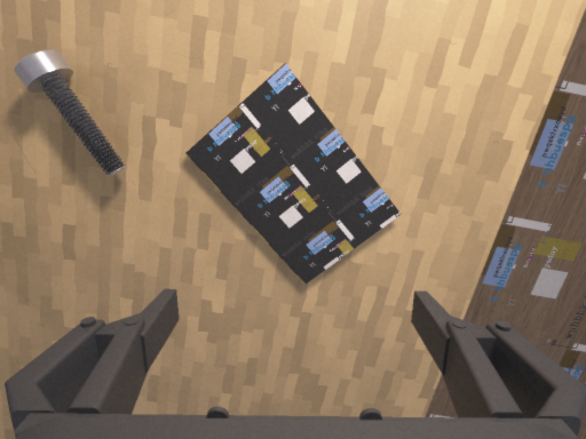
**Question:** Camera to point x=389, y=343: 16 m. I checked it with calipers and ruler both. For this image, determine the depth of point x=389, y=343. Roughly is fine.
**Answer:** About 16 in, going by the photo. Is 16 m a typo?

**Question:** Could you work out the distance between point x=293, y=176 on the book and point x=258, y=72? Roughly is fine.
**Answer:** 4 in

